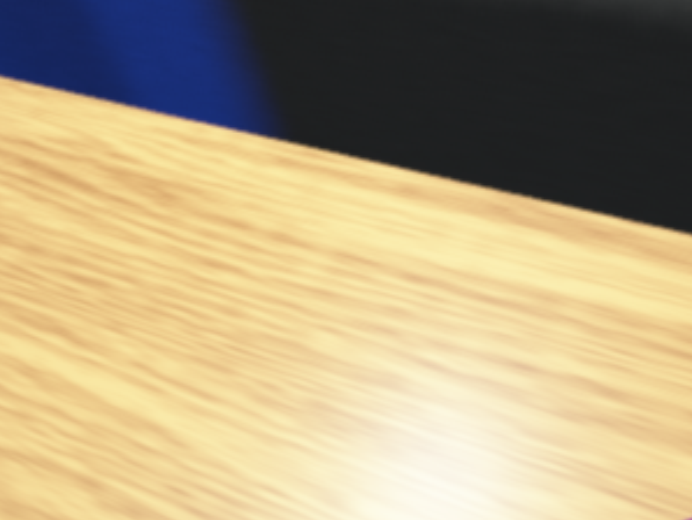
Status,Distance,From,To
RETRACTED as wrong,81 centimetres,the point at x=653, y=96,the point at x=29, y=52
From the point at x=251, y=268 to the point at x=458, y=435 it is 10 centimetres.
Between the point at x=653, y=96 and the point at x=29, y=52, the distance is 70 centimetres.
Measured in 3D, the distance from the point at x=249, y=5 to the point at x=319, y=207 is 44 centimetres.
